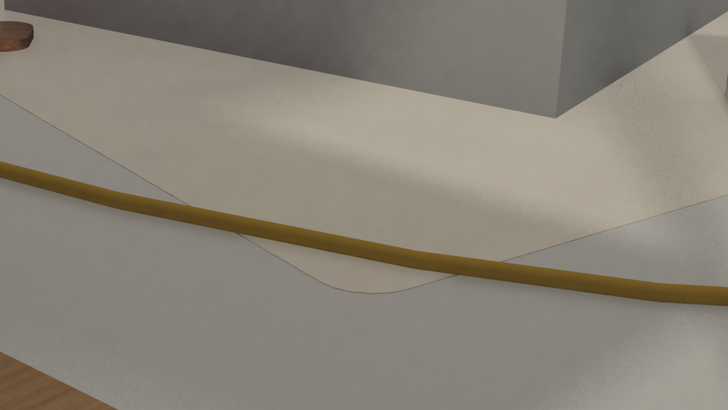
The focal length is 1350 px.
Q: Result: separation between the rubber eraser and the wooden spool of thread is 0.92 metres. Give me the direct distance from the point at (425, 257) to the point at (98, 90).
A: 0.143 metres.
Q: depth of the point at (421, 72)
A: 0.383 metres.
